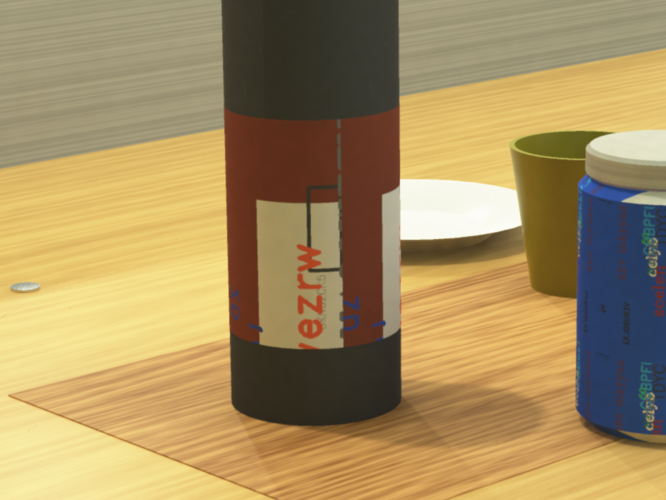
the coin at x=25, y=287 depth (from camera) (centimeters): 141
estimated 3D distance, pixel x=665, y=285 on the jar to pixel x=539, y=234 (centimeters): 28
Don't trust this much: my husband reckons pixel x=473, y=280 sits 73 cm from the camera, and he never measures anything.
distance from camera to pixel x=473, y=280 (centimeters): 142
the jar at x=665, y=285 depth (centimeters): 109
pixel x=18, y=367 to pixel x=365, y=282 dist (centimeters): 23
